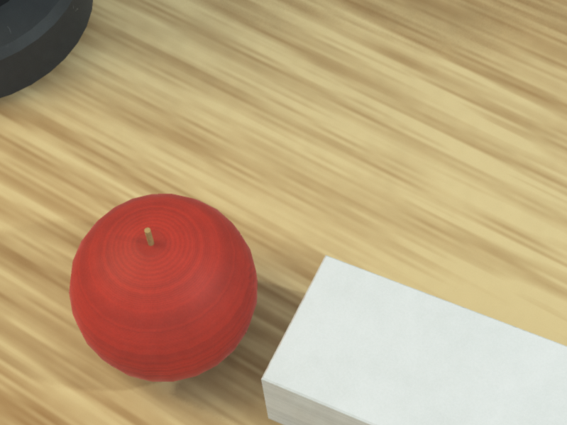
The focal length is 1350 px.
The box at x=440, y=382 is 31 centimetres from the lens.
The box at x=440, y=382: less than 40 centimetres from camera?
yes
